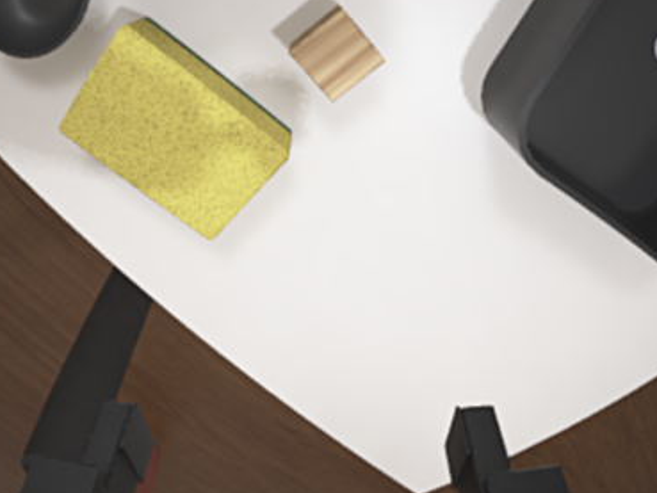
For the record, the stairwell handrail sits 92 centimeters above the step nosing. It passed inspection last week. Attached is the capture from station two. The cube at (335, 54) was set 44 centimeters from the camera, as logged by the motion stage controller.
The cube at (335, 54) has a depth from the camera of 44 centimeters.
